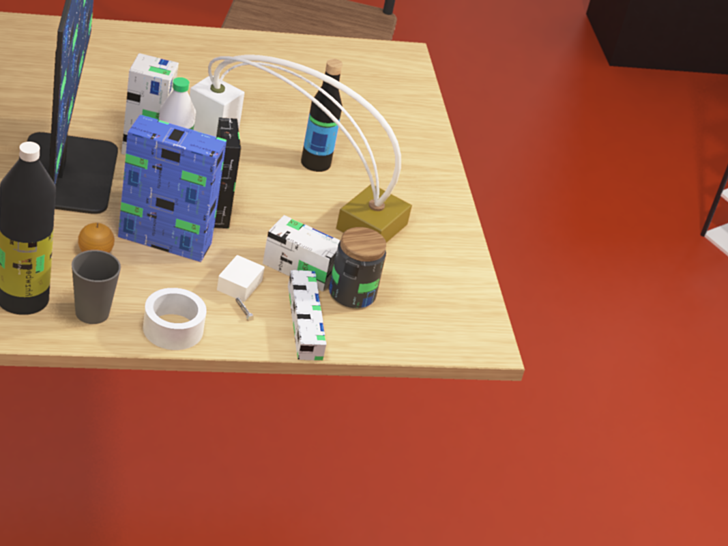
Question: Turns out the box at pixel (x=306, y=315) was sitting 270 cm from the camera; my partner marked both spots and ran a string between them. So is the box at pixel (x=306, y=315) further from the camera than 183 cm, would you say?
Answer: Yes.

